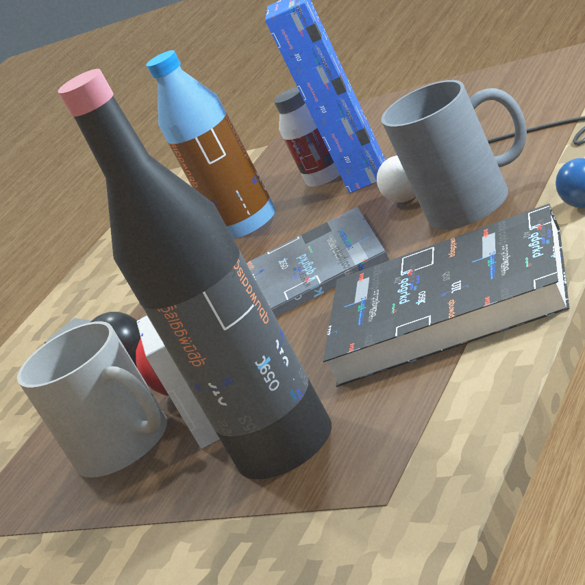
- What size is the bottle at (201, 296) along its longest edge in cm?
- 30.6 cm
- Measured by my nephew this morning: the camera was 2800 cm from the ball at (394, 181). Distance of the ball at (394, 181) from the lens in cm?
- That 2800 cm doesn't fit this picture. I'd estimate 124.9 cm.
